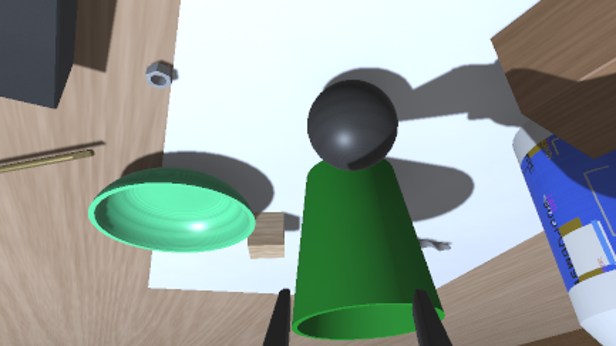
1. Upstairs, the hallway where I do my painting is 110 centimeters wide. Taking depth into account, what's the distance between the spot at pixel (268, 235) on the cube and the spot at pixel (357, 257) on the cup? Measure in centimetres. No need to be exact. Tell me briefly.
Straight line: 10 centimeters.
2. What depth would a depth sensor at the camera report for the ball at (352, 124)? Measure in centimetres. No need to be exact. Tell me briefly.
Somewhere near 17 centimeters.
